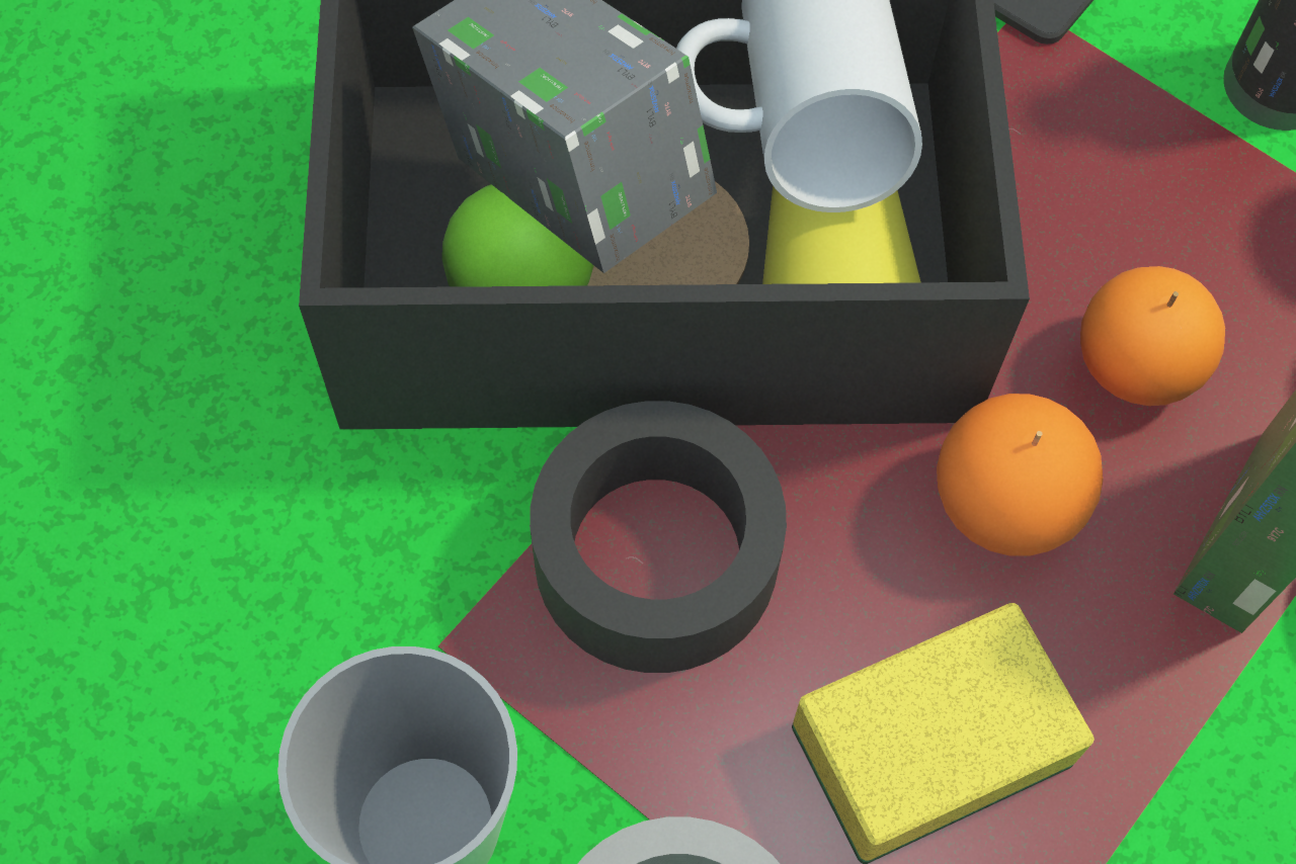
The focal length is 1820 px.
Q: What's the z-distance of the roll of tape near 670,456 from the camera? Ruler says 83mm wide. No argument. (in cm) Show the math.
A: Physical size ~ 8.3 cm (given)
Edge pixels: (531, 536), (784, 536)
Size in the image = 784 - 531 = 253 px
Depth = focal length * physical size / size in the image = 1820 * 8.3 / 253 = 59.7 cm
